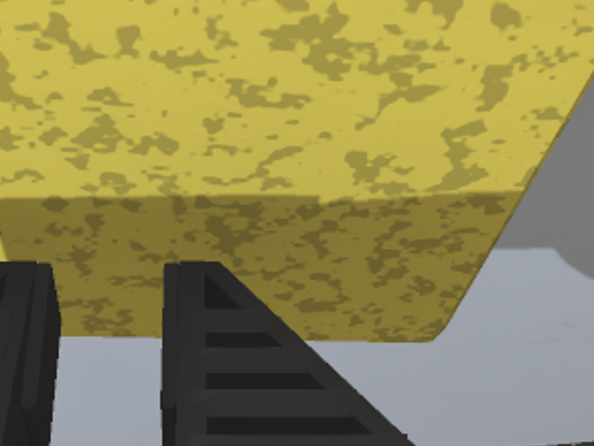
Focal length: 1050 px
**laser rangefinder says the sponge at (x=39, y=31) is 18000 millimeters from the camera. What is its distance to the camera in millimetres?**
About 99 millimeters, going by the photo. Is 18000 millimeters a typo?

